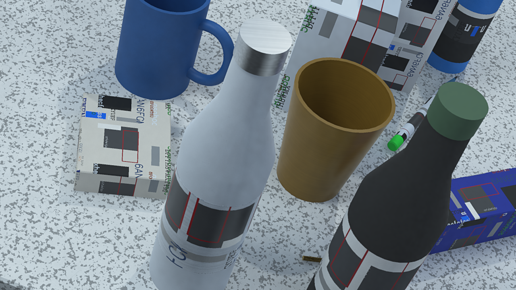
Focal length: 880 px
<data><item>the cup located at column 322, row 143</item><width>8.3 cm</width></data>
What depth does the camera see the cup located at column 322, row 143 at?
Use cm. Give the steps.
True span ≈ 8.3 cm (your figure)
Endpoints: (290, 102), (364, 156)
Span in the image = √((364 - 290)² + (156 - 102)²) = 92 px
Depth = focal length · true span / span in the image = 880 · 8.3 / 92 = 79.4 cm
